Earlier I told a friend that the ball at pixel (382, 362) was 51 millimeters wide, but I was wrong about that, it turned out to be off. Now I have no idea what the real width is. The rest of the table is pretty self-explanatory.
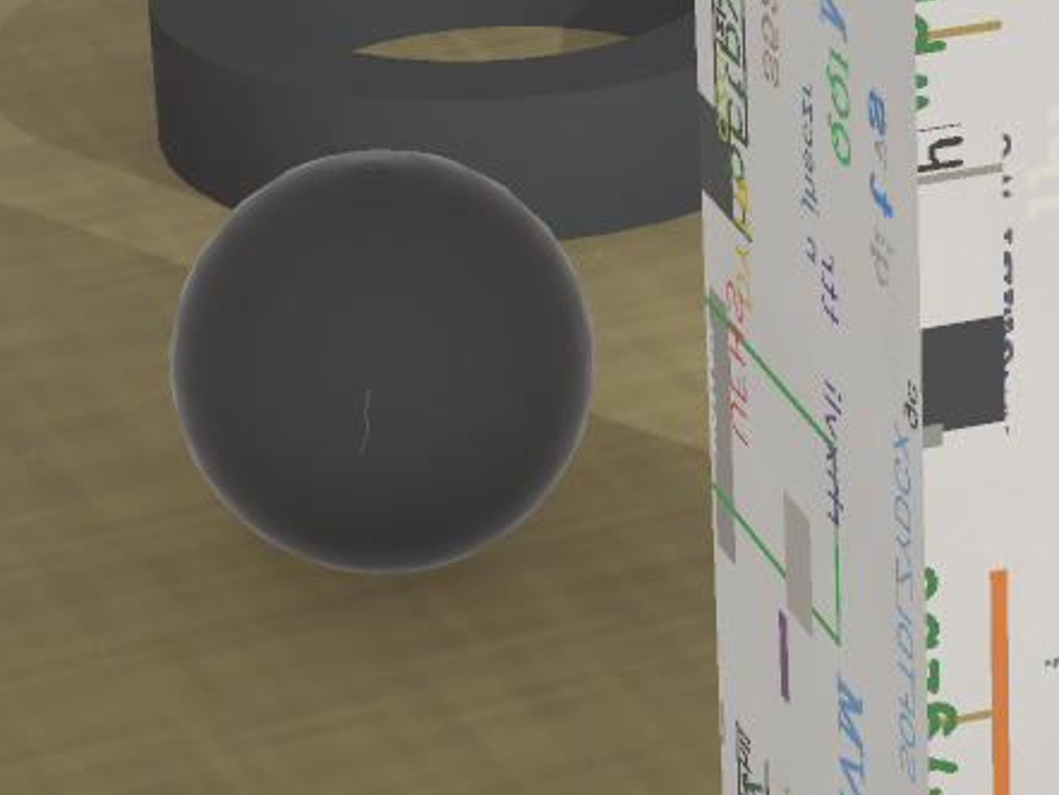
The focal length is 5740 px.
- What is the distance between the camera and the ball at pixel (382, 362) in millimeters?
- 740 millimeters
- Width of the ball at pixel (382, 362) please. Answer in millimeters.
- 55 millimeters
